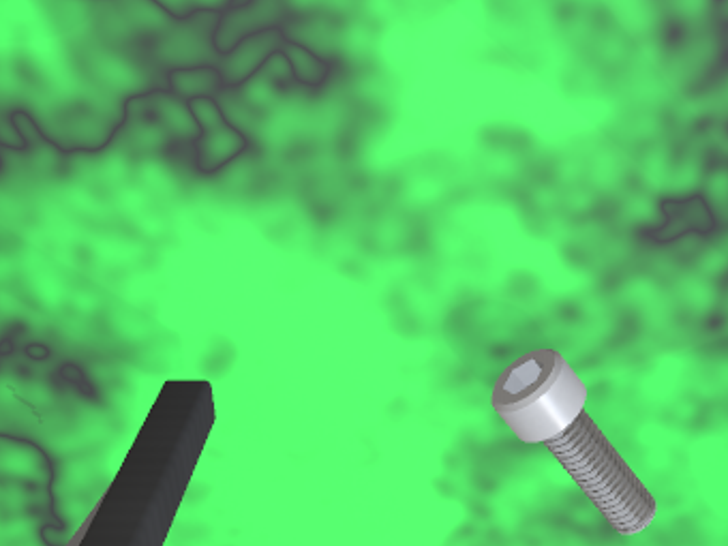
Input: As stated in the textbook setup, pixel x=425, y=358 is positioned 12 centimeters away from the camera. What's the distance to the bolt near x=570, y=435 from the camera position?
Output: Measured from the camera, the bolt near x=570, y=435 is 11.4 centimeters away.
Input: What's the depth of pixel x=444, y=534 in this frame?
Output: Relative to the camera, pixel x=444, y=534 sits at a depth of 13.3 centimeters.
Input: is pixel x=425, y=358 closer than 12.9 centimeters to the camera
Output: yep
